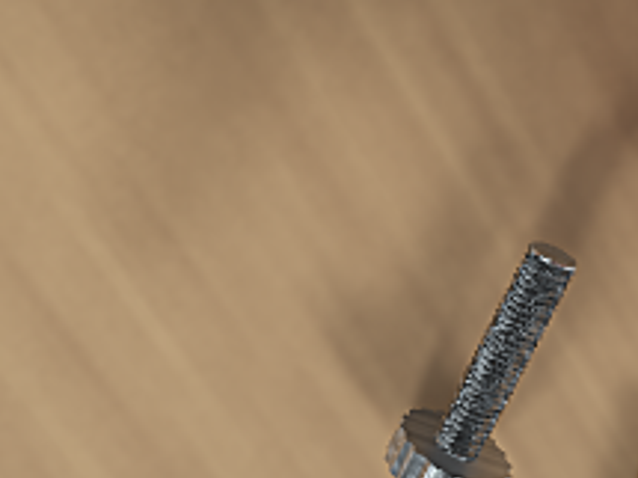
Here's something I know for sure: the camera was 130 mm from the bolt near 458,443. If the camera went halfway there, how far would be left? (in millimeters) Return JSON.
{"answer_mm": 65}

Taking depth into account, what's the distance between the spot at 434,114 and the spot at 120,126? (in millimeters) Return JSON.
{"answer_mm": 35}

